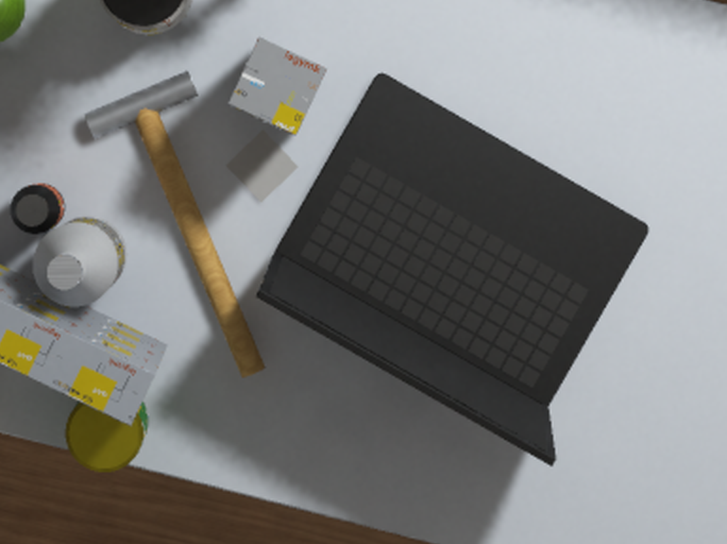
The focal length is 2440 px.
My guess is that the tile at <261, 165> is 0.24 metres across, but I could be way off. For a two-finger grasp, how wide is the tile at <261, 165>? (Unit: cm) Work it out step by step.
Distance from the camera ≈ 240.2 cm
Opposite edges: (244, 184), (280, 148)
Apparent span = √((280 - 244)² + (184 - 148)²) = 51 px
Actual span = distance from the camera · apparent span / focal length = 240.2 · 51 / 2440 = 5.0 cm
